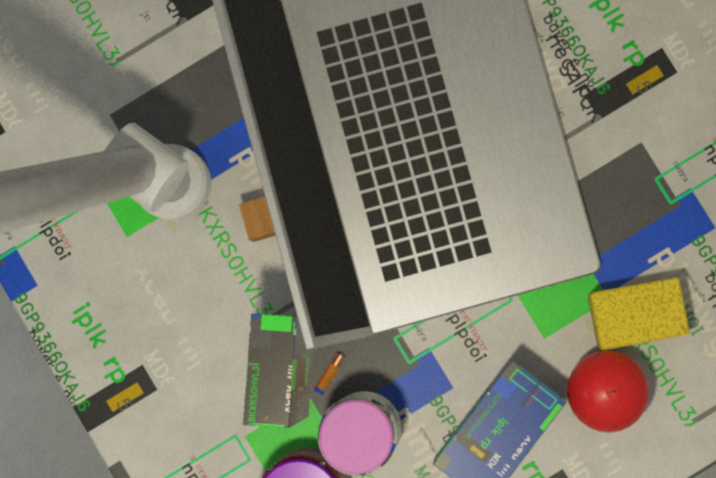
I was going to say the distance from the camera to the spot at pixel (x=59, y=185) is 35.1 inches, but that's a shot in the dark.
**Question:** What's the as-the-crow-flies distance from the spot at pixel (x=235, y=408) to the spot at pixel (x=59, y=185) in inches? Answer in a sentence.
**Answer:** Measured in 3D, the distance from the spot at pixel (x=235, y=408) to the spot at pixel (x=59, y=185) is 17.1 inches.

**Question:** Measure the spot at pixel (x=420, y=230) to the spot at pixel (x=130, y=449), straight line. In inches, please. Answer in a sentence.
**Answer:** As the crow flies, the spot at pixel (x=420, y=230) to the spot at pixel (x=130, y=449) is 14.4 inches.

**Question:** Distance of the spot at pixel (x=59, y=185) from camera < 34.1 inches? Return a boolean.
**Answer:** False

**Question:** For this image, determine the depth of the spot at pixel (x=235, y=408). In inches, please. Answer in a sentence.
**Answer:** The camera sees the spot at pixel (x=235, y=408) at a depth of 58.1 inches.

